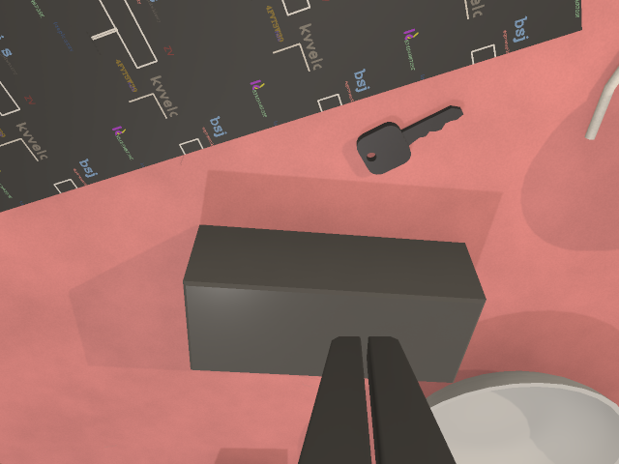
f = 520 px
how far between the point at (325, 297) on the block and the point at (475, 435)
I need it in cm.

18 cm.

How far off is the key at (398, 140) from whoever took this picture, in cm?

20 cm.

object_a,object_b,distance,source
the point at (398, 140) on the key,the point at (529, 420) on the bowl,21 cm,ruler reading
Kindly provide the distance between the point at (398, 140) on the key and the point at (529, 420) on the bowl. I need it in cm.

21 cm.

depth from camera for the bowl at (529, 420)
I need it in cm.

31 cm.

